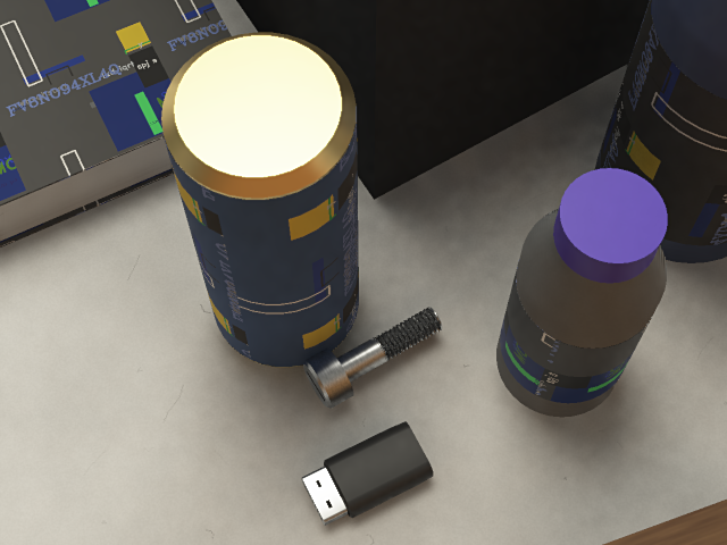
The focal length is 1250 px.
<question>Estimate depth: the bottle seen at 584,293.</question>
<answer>35.9 cm</answer>
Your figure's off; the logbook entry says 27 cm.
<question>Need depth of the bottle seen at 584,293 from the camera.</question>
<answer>27 cm</answer>
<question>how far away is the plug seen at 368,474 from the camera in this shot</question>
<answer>31.5 cm</answer>
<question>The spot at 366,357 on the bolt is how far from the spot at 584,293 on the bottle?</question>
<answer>7.5 cm</answer>
